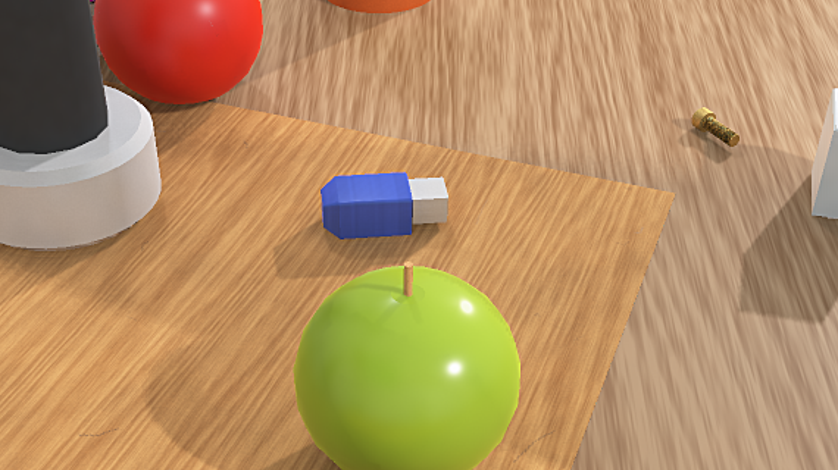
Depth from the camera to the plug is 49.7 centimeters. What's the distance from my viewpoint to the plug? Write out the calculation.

Depth = 49.7 cm, as given
No estimate is needed, so the answer is 49.7 cm.
